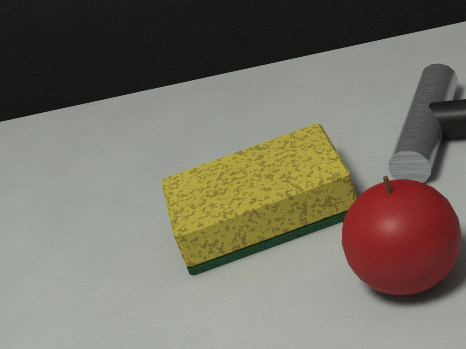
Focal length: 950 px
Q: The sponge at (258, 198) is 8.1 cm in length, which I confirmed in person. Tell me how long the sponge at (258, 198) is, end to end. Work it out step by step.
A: Physical size ~ 8.1 cm (from the question)
Answer: 8.1 cm
